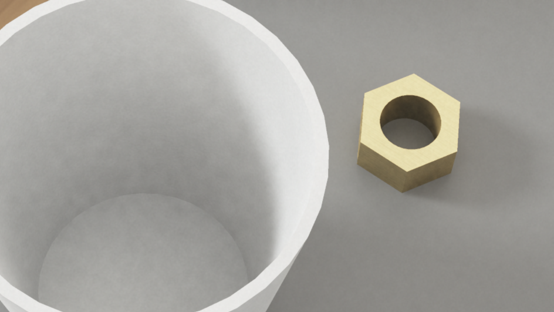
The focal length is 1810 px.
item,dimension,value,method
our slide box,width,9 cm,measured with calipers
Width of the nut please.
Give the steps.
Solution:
Distance from the camera ~ 48.2 cm
Edges: (359, 129), (457, 137)
Size in the image = sqrt((457 - 359)**2 + (137 - 129)**2) = 98 px
Actual size = distance from the camera * size in the image / focal length = 48.2 * 98 / 1810 = 2.6 cm
